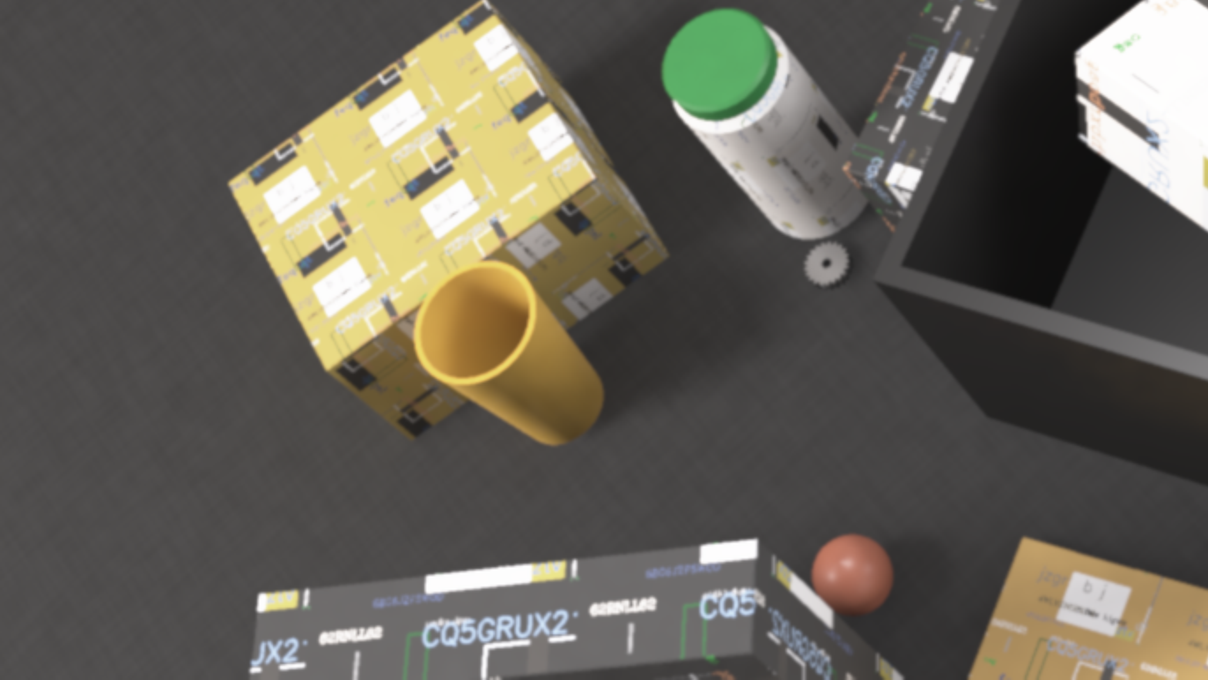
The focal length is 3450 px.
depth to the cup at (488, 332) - 1.82 meters
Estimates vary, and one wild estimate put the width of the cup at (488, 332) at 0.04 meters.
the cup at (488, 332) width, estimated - 0.06 meters
